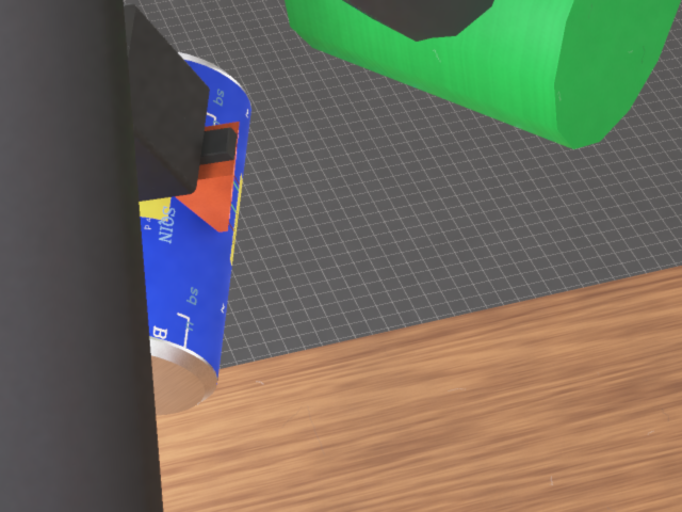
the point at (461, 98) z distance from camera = 58.2 cm
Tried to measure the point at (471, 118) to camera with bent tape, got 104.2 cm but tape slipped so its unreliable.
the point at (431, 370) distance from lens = 100.8 cm
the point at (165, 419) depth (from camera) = 98.3 cm
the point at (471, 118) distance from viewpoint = 222 cm
